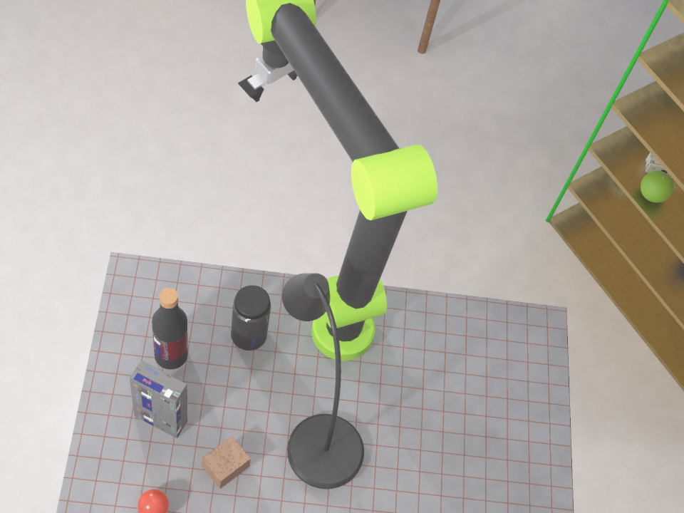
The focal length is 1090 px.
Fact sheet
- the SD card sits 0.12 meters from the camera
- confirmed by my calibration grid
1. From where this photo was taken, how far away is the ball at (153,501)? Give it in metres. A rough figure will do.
1.8
